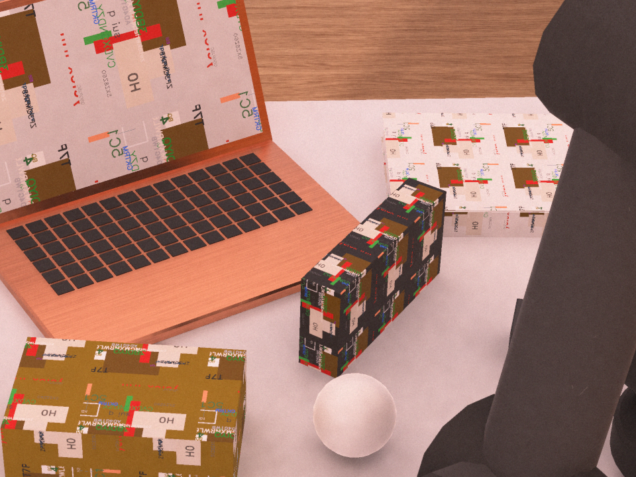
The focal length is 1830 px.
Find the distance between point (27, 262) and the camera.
~5.4 ft
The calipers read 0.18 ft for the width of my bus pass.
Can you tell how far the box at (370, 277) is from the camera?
~5 ft
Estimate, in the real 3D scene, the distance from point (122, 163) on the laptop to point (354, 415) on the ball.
~1.4 ft
